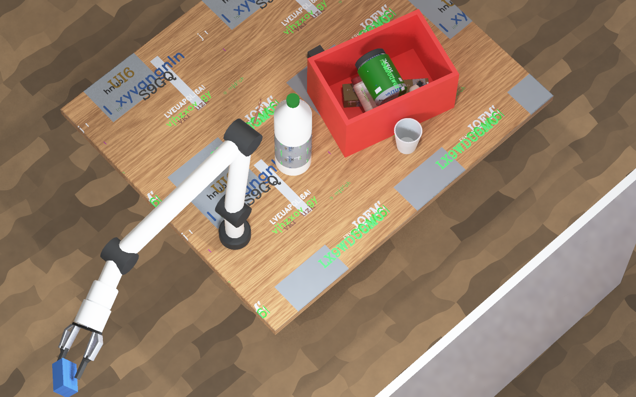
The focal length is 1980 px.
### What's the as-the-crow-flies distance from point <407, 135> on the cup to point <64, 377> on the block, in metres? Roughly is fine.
1.1m

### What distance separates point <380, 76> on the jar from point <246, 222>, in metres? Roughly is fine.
0.5m

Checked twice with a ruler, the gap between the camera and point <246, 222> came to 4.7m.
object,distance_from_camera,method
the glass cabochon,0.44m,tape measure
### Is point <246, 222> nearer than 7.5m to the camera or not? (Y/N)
Y

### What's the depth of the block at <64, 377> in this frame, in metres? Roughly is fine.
4.3m

